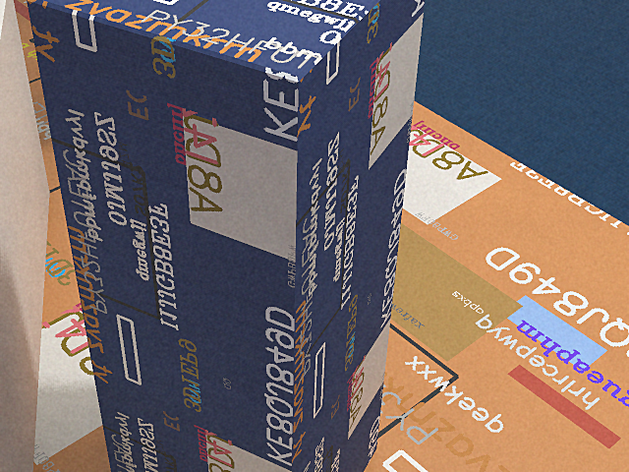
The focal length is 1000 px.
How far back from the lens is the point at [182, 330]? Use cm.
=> About 28.3 cm.
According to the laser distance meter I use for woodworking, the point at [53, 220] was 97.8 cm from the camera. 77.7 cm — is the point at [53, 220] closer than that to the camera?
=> No
